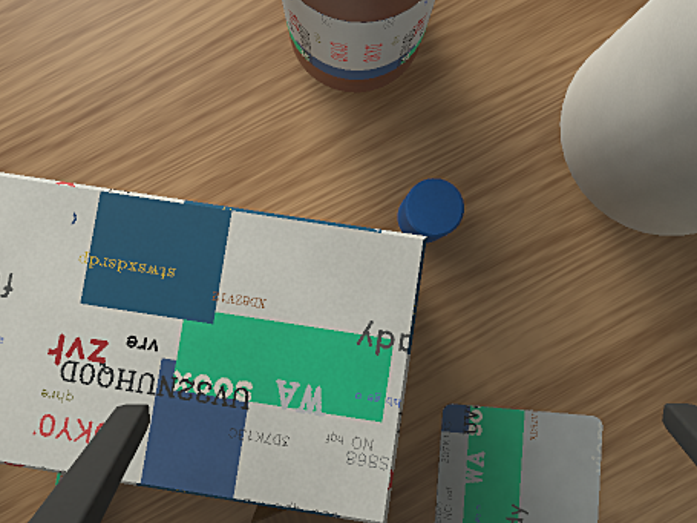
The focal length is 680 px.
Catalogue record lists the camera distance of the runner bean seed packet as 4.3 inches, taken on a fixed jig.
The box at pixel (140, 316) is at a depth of 6 inches.
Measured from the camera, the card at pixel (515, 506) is 9 inches away.
